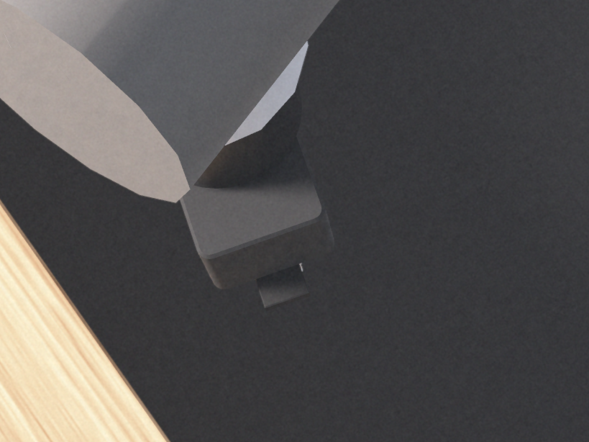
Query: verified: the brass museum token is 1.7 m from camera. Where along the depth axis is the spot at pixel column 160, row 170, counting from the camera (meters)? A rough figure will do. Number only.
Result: 0.64
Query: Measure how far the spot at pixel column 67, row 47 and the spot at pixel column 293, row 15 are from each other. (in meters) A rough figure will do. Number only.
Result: 0.08
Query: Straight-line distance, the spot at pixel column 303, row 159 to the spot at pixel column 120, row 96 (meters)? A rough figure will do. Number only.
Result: 0.19
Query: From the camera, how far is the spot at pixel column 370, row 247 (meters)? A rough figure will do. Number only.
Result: 1.97
